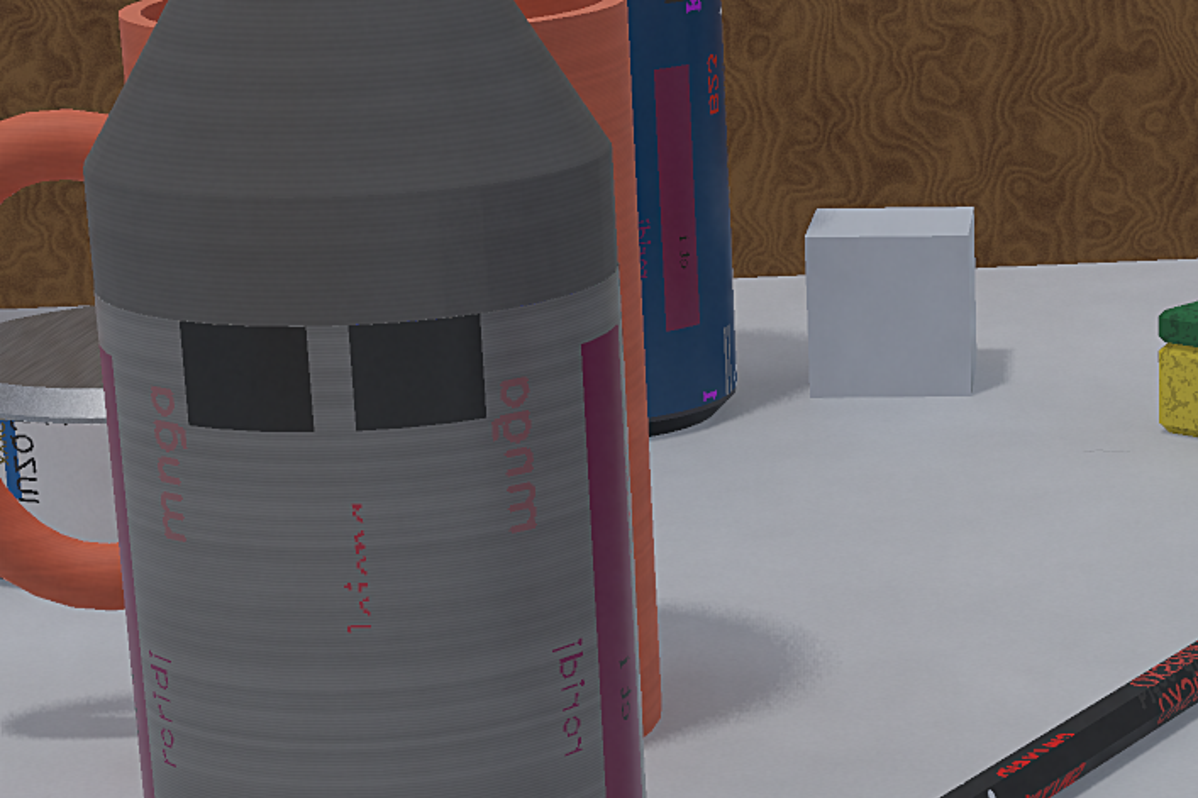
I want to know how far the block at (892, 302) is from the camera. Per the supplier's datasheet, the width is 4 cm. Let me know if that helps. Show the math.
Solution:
True span ≈ 4.0 cm (given)
Edge pixels: (807, 303), (975, 301)
Span in the image = √((975 − 807)² + (303 − 301)²) = 168 px
Focal length ≈ 3620 px
Distance from the camera = focal length × true span / span in the image = 3620 × 4.0 / 168 = 86.2 cm
